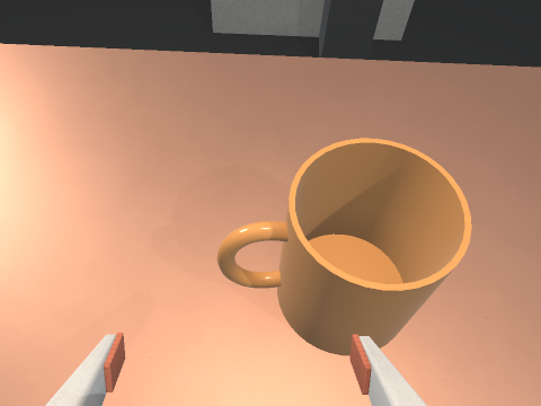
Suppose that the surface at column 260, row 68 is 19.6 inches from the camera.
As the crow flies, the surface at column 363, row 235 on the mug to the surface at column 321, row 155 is 4.6 inches.
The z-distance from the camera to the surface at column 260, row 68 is 19.6 inches.
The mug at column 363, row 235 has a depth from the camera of 15 inches.
